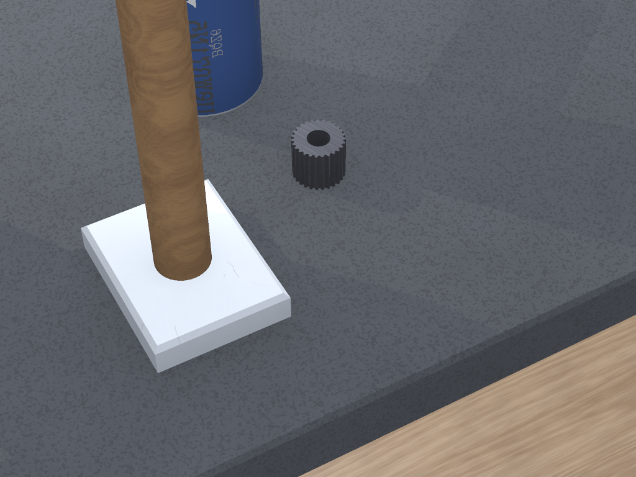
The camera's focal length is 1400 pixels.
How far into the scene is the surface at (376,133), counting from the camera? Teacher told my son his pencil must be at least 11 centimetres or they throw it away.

60.2 centimetres

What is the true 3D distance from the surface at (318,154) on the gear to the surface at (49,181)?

11.5 centimetres

